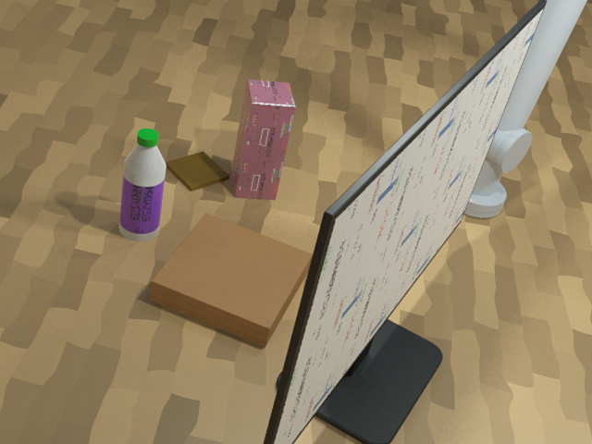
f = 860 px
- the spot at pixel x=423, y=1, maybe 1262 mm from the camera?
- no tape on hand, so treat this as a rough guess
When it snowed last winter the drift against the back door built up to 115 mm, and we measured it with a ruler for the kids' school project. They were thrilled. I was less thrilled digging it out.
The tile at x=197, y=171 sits 1467 mm from the camera.
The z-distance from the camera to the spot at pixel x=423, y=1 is 2239 mm.
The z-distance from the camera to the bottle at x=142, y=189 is 1252 mm.
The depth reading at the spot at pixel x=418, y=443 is 1112 mm.
